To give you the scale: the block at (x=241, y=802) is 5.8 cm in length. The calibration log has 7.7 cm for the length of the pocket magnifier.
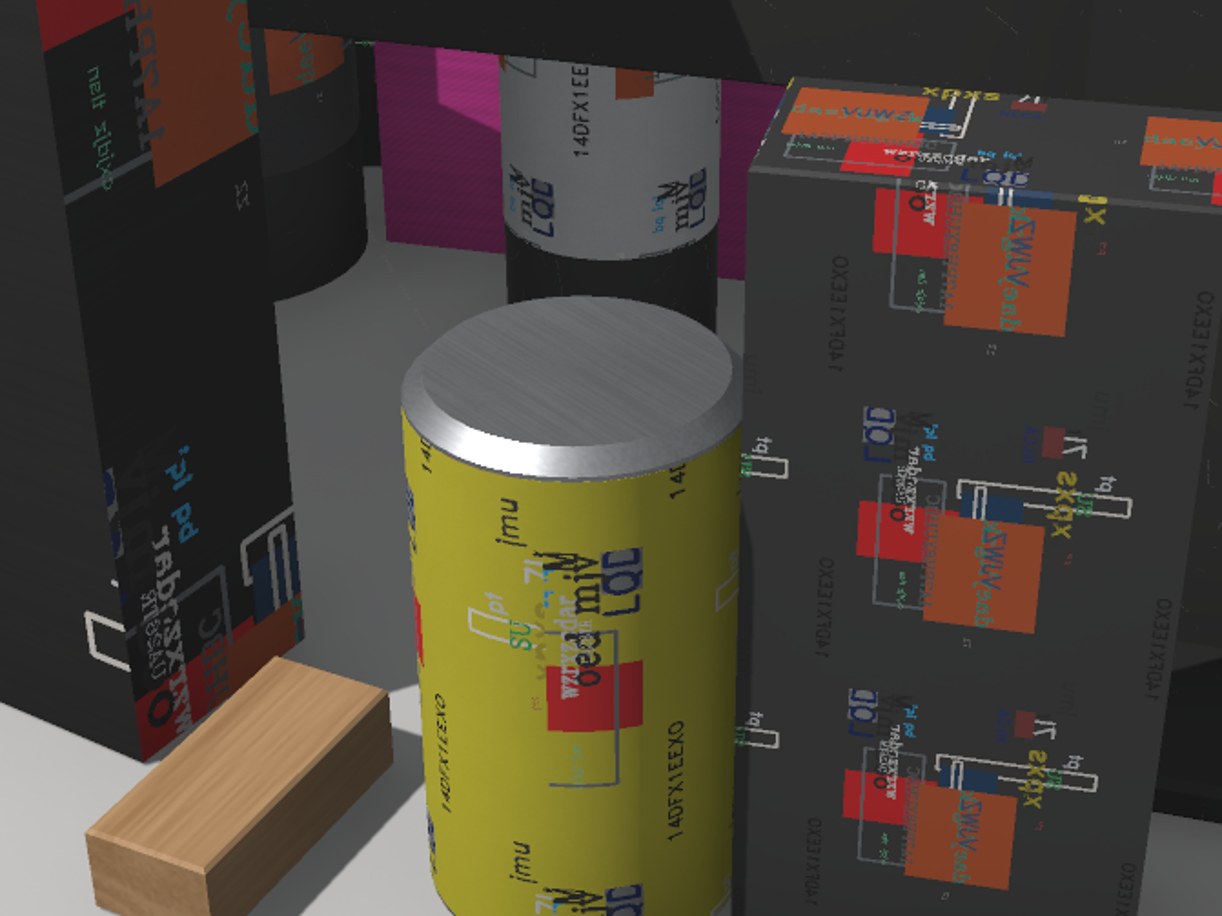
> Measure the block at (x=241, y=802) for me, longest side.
5.8 cm
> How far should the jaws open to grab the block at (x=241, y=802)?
About 2.8 cm
